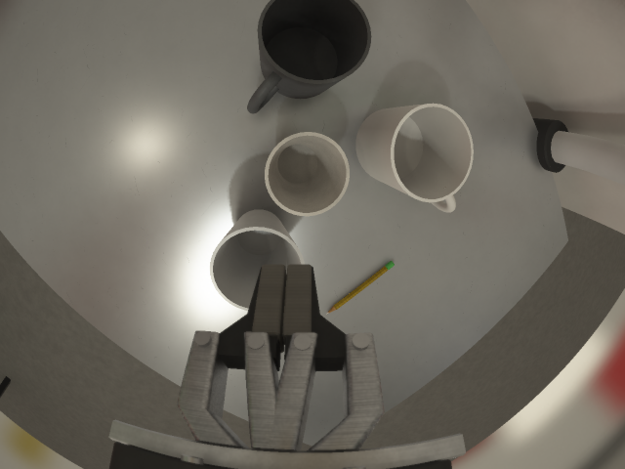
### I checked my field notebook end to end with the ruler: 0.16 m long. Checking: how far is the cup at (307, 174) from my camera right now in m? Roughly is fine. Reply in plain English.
The cup at (307, 174) has a depth from the camera of 0.31 m.

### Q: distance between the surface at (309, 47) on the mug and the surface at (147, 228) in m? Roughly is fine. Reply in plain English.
Measured point to point, the surface at (309, 47) on the mug and the surface at (147, 228) are 0.28 m apart.

